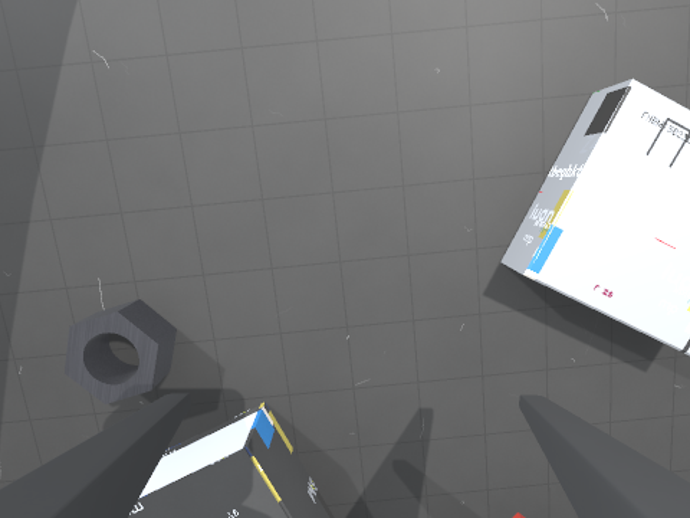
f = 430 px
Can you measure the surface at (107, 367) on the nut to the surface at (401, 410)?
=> 11.9 cm
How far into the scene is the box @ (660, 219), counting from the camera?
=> 14.1 cm
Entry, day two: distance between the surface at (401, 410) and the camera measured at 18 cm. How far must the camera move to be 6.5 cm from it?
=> 11.5 cm
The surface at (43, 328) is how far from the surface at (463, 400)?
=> 17.2 cm
